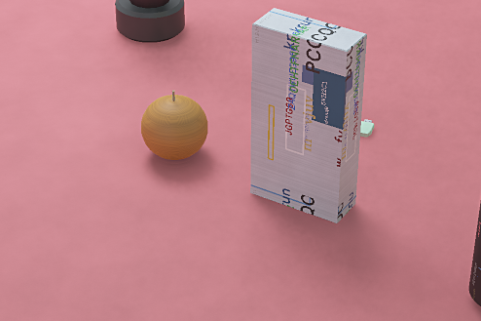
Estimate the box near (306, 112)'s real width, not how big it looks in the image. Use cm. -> Approximately 9.4 centimetres
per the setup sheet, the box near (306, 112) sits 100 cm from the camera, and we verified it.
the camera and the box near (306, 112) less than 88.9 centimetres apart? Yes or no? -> No
